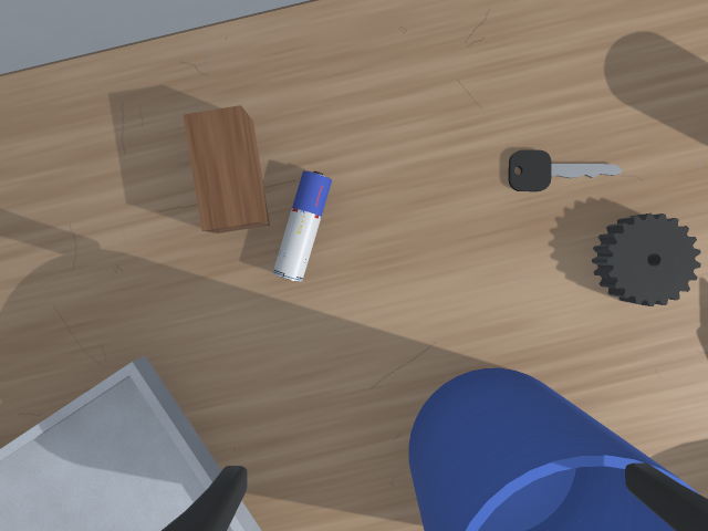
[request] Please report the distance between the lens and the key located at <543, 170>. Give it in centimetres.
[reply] Close to 25.3 cm.
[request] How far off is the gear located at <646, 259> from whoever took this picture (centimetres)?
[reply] Maybe 24.1 cm.
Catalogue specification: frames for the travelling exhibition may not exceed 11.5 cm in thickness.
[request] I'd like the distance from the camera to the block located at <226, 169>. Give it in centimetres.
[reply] 23.2 cm from the camera.
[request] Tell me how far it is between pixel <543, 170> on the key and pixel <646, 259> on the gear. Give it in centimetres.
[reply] roughly 6 cm
